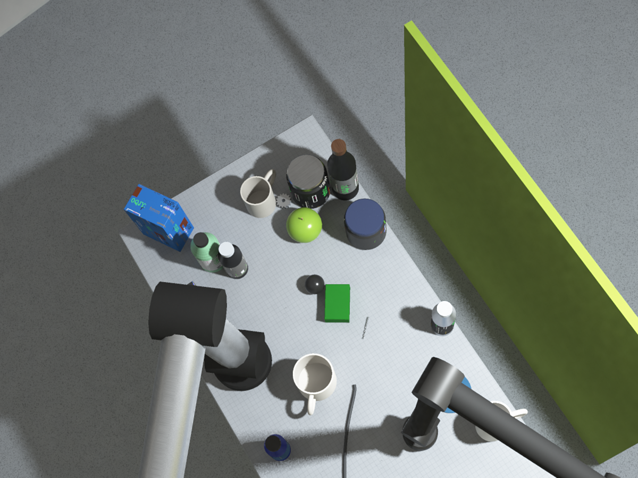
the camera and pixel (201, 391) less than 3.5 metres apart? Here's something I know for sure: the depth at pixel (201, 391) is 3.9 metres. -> No.
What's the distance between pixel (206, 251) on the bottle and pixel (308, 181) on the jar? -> In the real scene, pixel (206, 251) on the bottle and pixel (308, 181) on the jar are separated by 0.34 metres, point to point.
